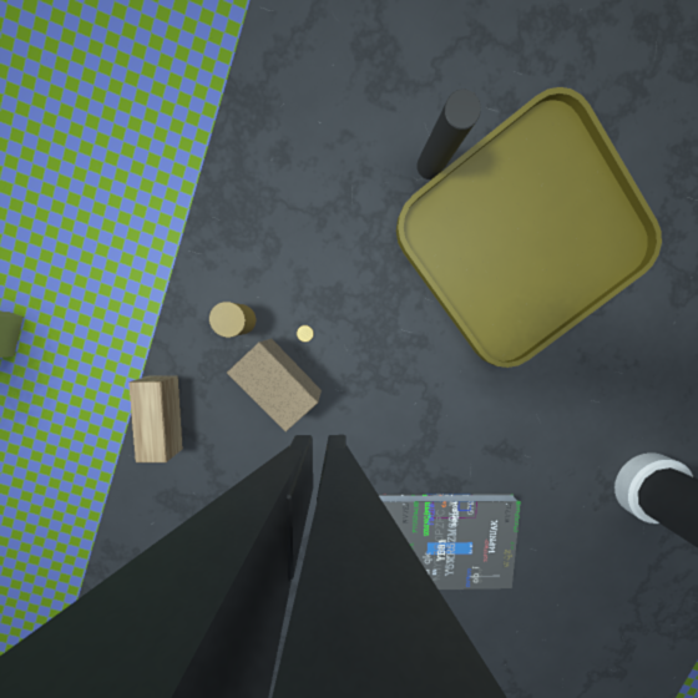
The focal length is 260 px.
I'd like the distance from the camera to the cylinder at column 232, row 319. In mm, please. 281 mm
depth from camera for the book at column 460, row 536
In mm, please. 345 mm
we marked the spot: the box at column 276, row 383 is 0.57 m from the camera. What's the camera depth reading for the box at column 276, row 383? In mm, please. 570 mm
